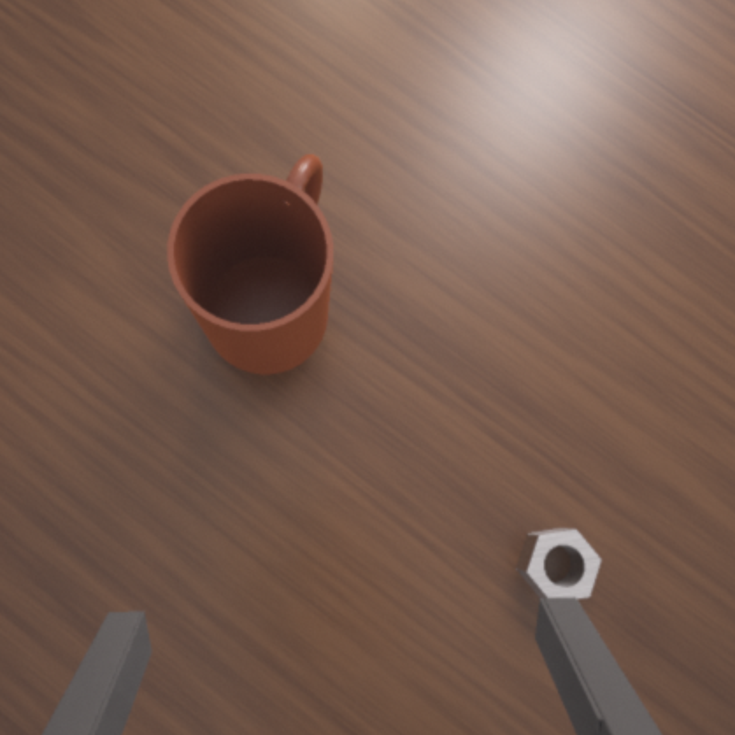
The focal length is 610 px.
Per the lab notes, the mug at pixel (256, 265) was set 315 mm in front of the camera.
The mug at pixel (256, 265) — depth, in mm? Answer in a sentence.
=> That's 315 mm.
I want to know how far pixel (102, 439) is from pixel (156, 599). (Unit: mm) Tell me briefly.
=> Straight line: 81 mm.
